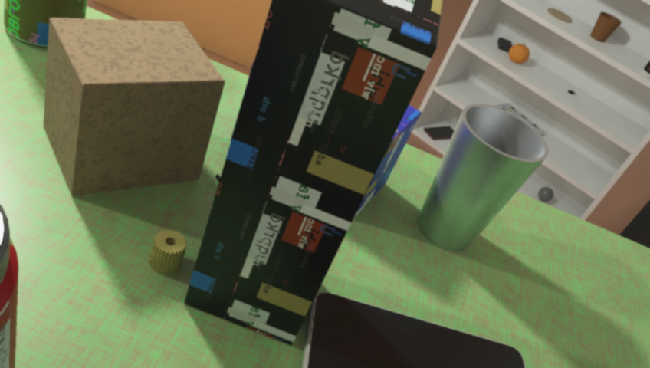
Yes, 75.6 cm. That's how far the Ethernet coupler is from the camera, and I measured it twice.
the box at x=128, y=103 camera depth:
39.6 cm
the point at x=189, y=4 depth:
235.7 cm
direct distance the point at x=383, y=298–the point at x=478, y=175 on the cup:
11.4 cm
